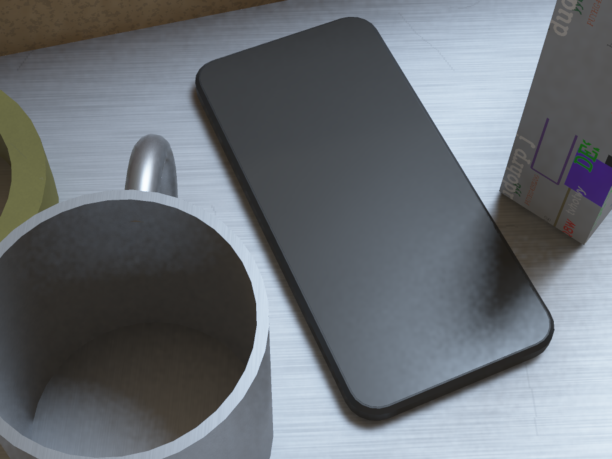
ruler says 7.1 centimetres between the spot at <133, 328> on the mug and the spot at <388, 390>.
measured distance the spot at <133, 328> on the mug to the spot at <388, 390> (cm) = 7.1
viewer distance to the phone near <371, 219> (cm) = 30.9
